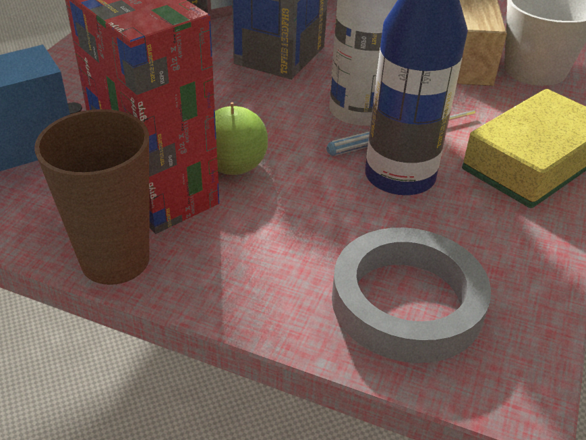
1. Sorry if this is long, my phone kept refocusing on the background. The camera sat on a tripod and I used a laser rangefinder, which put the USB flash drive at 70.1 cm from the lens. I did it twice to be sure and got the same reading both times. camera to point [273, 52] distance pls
73.1 cm, roughly.
